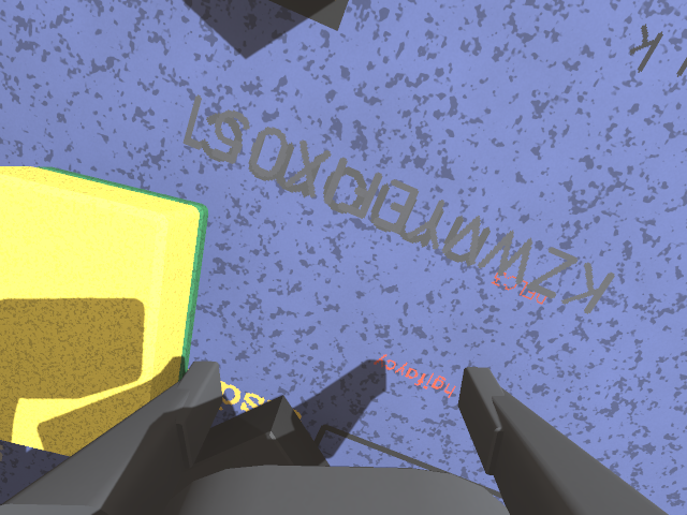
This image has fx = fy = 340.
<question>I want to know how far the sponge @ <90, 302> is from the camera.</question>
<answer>Around 10 centimeters</answer>
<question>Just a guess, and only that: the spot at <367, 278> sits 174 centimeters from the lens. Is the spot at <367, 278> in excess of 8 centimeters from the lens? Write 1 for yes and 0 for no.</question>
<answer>1</answer>
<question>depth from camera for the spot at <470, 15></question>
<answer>Around 10 centimeters</answer>
